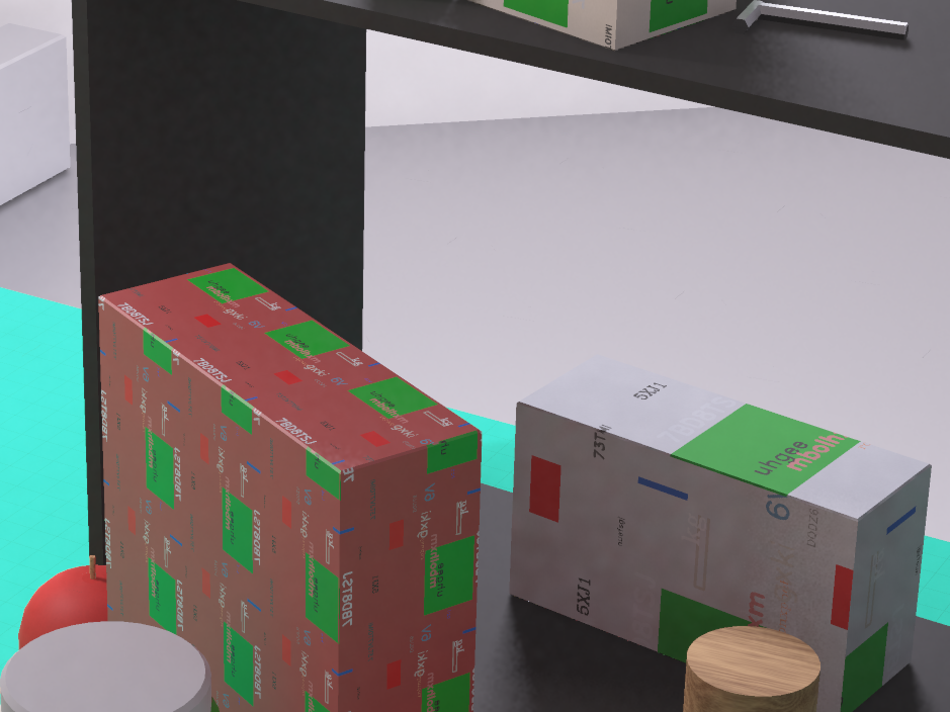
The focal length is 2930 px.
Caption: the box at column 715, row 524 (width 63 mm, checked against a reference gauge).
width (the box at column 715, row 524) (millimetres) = 63
